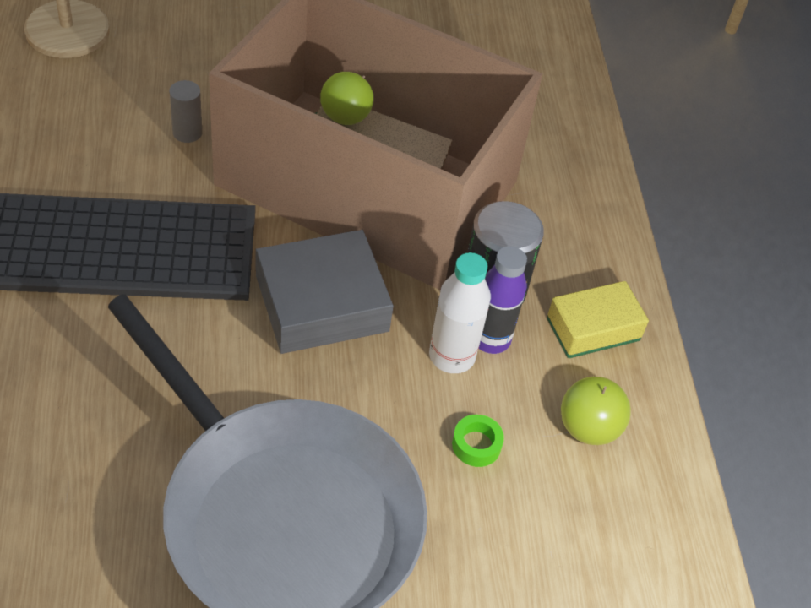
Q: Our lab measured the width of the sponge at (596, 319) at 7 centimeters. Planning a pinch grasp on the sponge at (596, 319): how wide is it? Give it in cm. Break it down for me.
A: Real span: about 7.0 cm (from the question)
Answer: 7.0 cm
